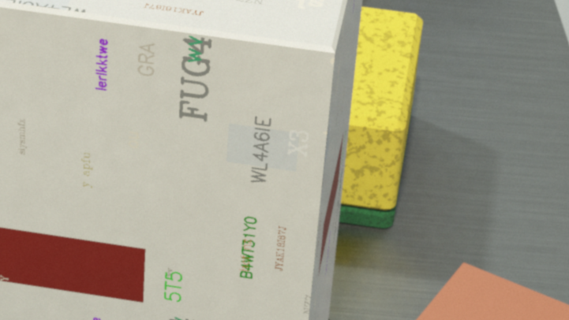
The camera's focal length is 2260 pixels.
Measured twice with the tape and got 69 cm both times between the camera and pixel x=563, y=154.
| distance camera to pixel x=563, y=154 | 69 cm. |
